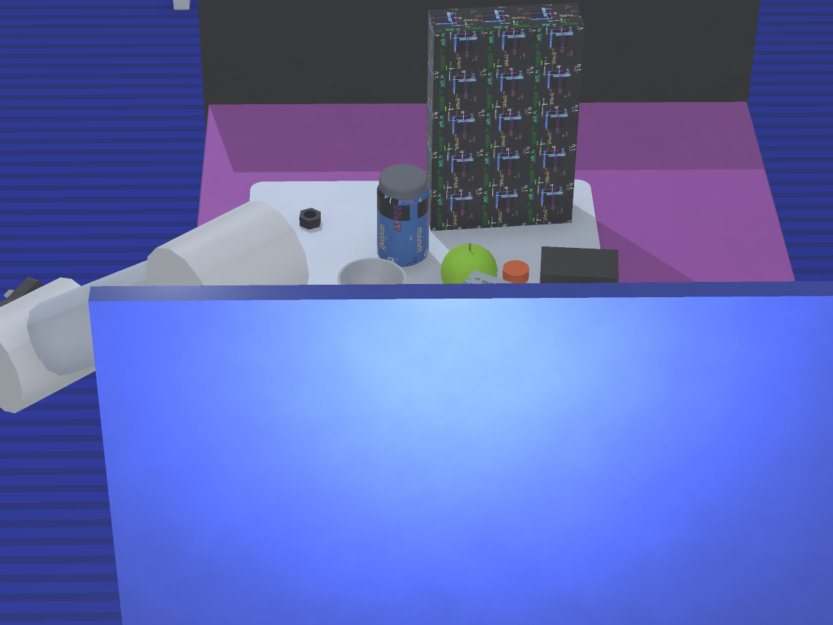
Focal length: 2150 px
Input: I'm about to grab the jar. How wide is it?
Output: 0.06 m
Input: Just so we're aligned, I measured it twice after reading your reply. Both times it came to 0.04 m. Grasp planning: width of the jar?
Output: 0.04 m
